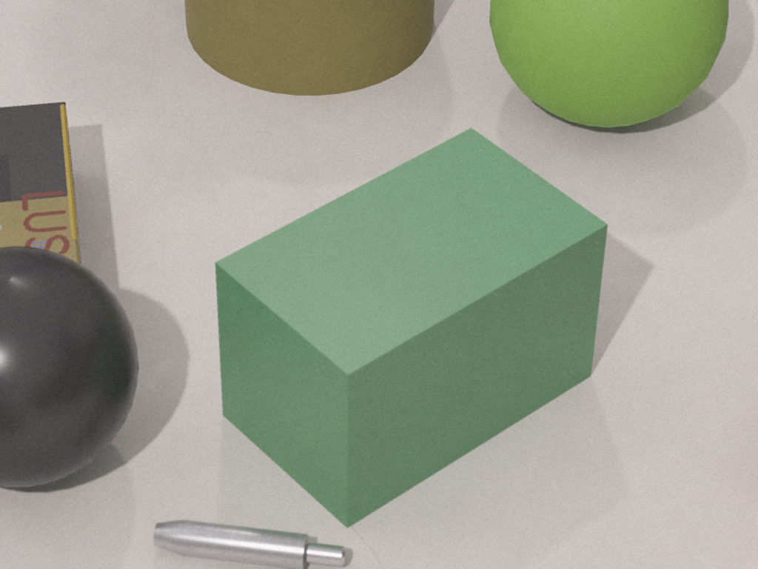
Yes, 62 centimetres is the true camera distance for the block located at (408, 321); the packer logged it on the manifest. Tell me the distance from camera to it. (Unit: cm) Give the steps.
Depth = 62.0 cm (your figure)
There's nothing to calculate: the depth is 62.0 cm.
